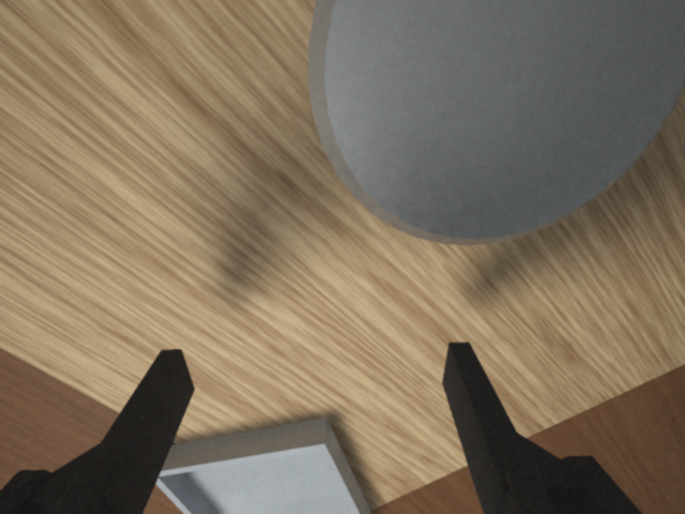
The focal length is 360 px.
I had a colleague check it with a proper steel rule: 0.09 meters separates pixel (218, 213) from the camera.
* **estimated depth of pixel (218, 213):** 0.09 meters
